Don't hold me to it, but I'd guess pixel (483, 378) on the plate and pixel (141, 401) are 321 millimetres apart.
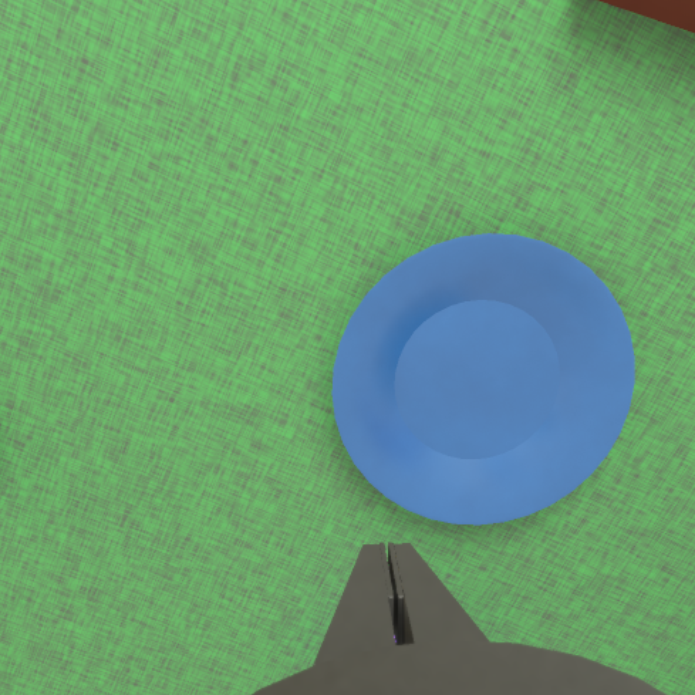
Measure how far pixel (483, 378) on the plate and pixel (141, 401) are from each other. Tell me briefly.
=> Close to 235 millimetres.
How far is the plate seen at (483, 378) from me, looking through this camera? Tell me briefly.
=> 366 millimetres.
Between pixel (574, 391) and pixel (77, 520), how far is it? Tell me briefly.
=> That's roughly 363 millimetres.
